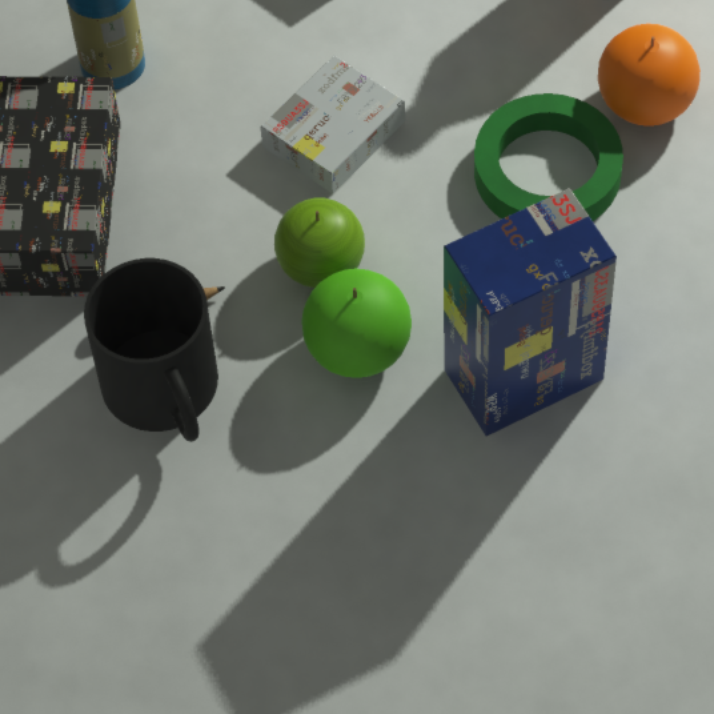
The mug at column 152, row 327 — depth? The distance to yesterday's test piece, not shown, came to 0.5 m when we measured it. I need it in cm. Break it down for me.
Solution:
Physical size ~ 8.1 cm
Endpoints: (93, 361), (211, 342)
Size in the image = sqrt((211 - 93)**2 + (361 - 342)**2) = 120 px
Focal length ~ 2450 px
Distance from the camera = focal length * physical size / size in the image = 2450 * 8.1 / 120 = 165.4 cm
